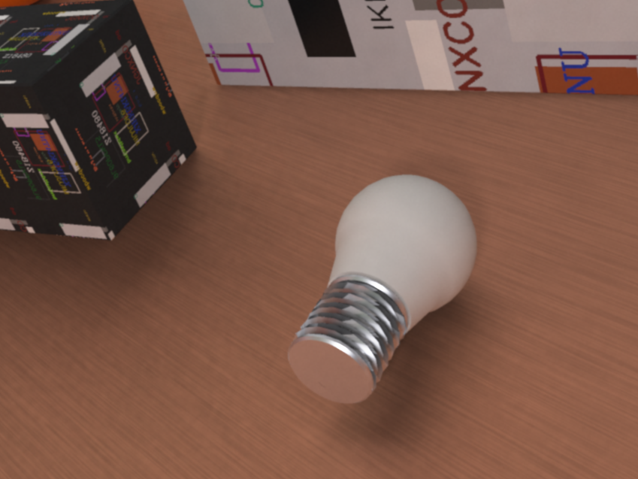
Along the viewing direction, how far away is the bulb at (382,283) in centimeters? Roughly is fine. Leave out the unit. 29
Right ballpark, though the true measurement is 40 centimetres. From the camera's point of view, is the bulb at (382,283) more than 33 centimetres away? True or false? True
